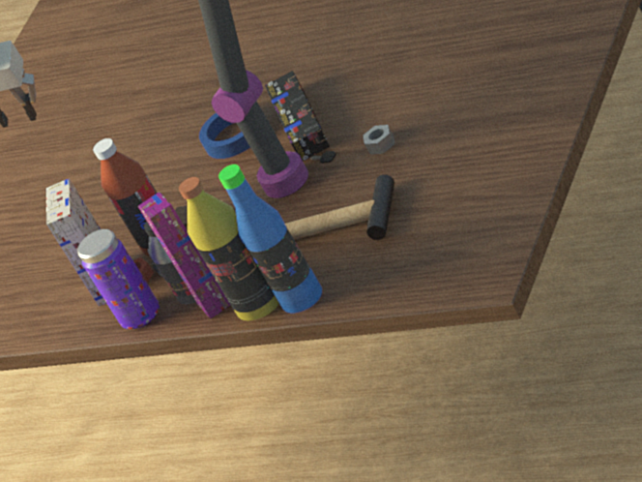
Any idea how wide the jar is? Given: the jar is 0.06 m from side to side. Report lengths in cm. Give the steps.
Physical size = 6.0 cm (your figure)
There's nothing to calculate: the width is 6.0 cm.
